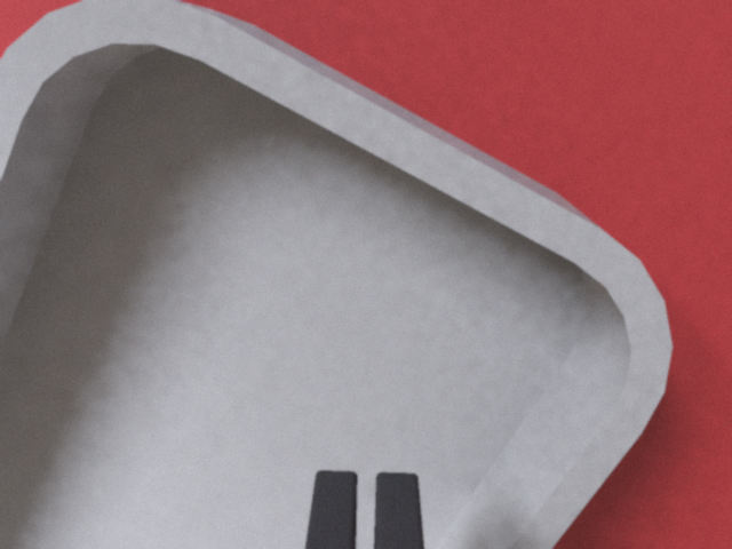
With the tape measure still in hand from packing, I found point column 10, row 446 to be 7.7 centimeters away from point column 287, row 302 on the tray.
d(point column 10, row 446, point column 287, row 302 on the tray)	7.7 centimeters.
